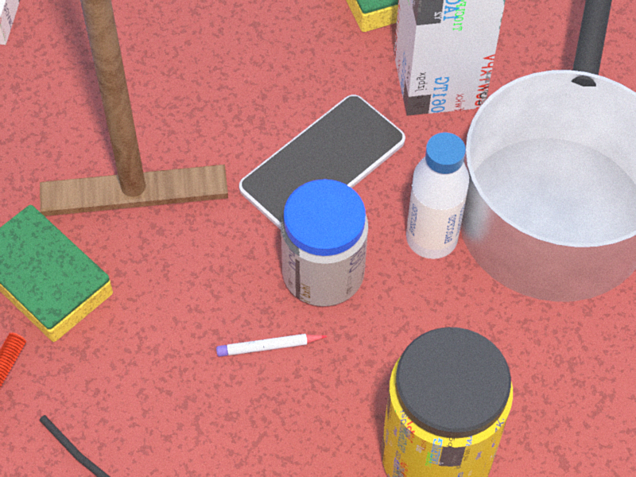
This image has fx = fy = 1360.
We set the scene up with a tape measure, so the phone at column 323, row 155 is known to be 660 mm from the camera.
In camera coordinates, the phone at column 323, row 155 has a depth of 660 mm.
